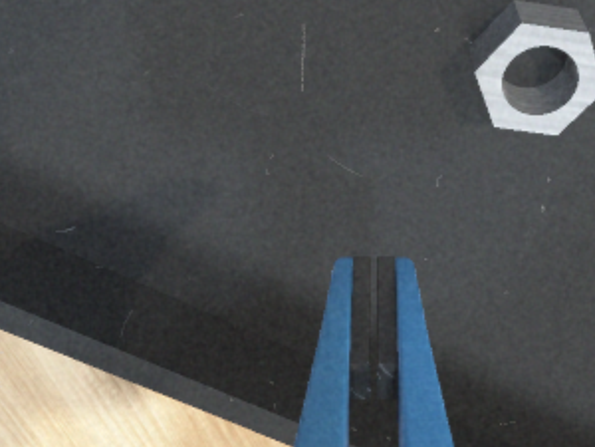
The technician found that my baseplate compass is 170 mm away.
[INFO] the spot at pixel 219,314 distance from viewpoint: 203 mm
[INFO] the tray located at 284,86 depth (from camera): 172 mm
